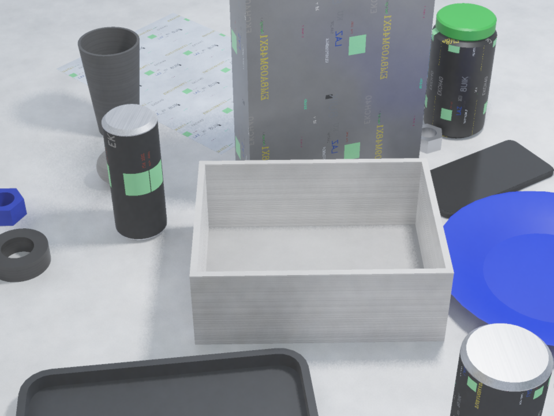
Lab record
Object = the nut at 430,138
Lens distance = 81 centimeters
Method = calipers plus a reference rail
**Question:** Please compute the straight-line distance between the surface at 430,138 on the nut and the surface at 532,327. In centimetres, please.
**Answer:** 21.8 centimeters

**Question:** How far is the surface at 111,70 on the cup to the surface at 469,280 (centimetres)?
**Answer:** 32.8 centimeters

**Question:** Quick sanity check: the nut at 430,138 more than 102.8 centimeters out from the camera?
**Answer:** No

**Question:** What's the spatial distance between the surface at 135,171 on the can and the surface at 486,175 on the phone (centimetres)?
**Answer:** 28.1 centimeters

